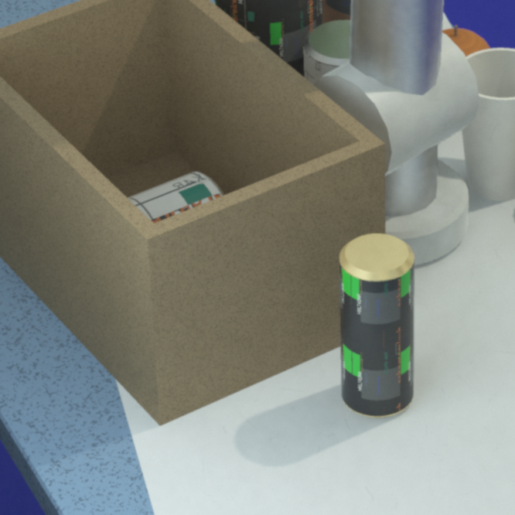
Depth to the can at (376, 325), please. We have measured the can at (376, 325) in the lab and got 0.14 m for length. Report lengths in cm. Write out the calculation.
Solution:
Physical size = 14.0 cm (from the question)
Endpoints: (376, 233), (376, 417)
Size in the image = 417 - 233 = 184 px
Focal length ~ 2610 px
Depth = focal length * physical size / size in the image = 2610 * 14.0 / 184 = 198.6 cm
